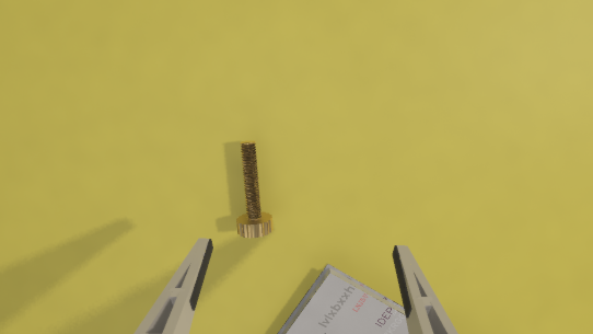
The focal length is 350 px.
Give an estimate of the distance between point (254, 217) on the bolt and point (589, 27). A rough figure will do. approx 0.2 m
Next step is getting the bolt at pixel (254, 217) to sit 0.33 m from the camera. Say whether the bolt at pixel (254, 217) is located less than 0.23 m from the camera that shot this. Yes.
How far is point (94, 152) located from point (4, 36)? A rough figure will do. About 0.07 m.
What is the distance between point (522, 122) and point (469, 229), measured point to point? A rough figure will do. I get 0.07 m.
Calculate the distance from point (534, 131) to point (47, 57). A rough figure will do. Estimated: 0.26 m.
